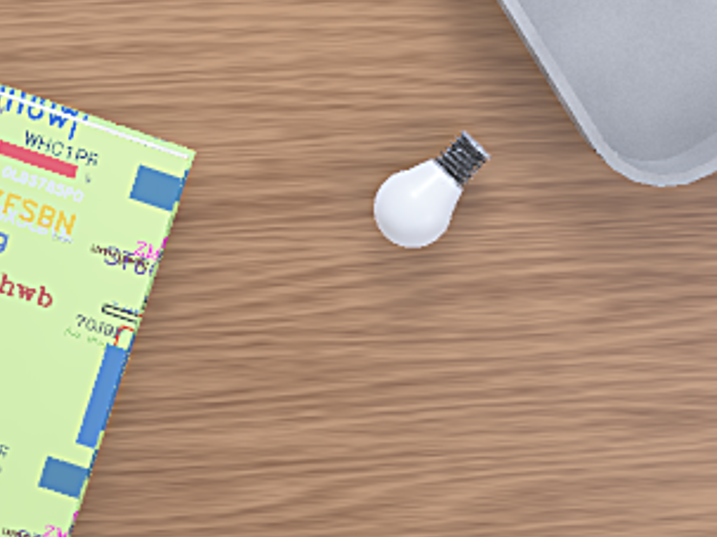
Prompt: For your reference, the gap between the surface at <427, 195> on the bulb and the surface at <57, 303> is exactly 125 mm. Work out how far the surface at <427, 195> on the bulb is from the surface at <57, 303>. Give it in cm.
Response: I get 12.5 cm.

